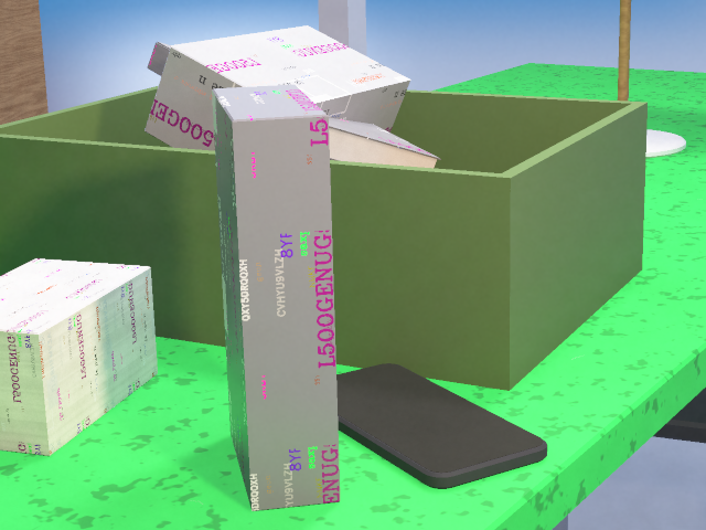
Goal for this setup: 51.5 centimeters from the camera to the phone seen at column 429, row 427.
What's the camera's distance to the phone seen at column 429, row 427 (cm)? 69.4 cm
